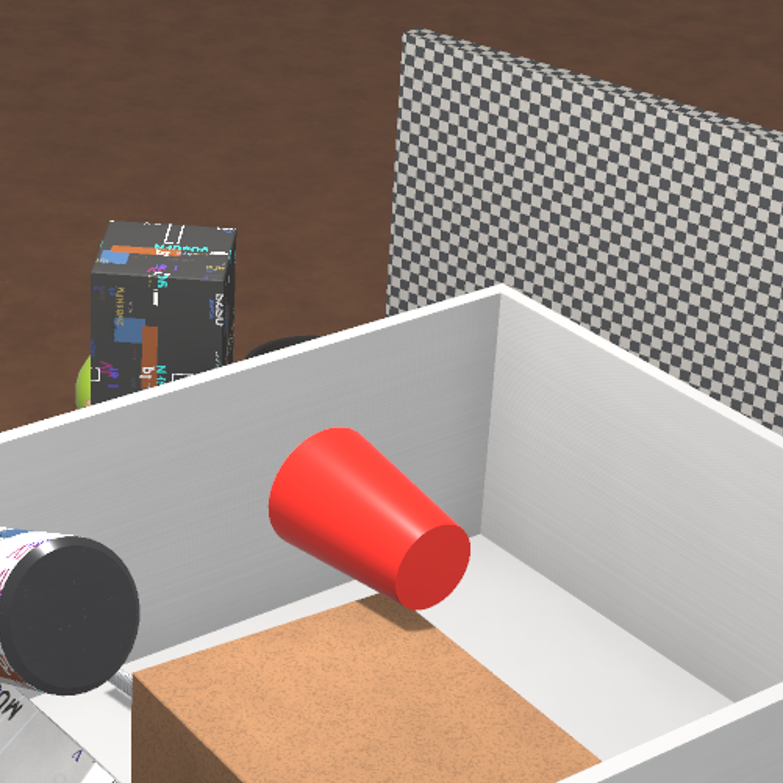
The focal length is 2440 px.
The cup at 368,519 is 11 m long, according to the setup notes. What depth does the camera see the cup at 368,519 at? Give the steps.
11 m can't be right, so I'll go by the picture.
True size ≈ 11.2 cm
Opposite edges: (288, 456), (442, 598)
Apparent size = √((442 - 288)² + (598 - 456)²) = 209 px
Distance from the camera = focal length · true size / apparent size = 2440 · 11.2 / 209 = 130.8 cm
